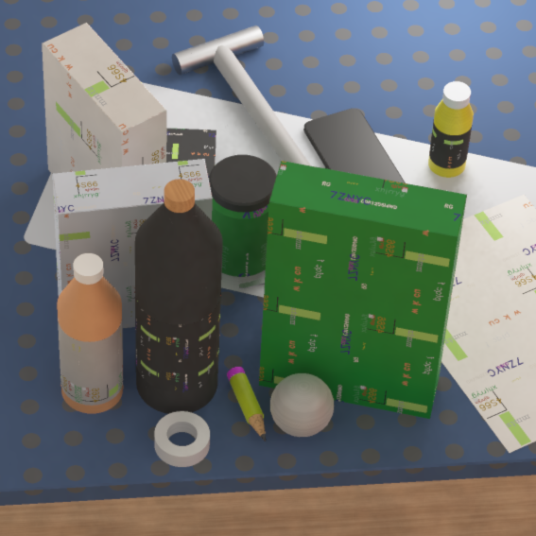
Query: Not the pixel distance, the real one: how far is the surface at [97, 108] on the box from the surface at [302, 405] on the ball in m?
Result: 0.38m
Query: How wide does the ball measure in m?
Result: 0.06m
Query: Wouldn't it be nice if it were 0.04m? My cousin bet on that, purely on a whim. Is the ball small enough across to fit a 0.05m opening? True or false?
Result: false
